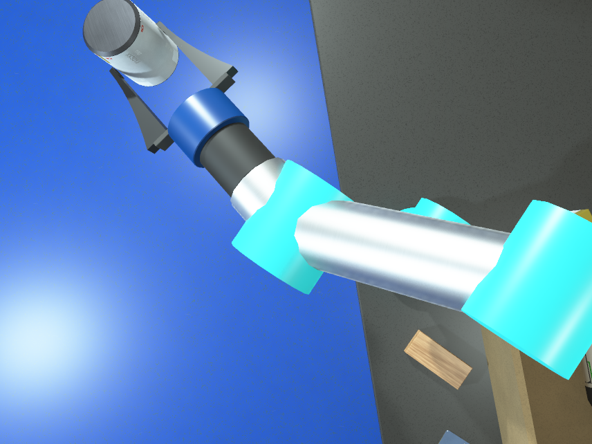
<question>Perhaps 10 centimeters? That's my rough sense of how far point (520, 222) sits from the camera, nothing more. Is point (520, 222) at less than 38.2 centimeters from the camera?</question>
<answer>No</answer>
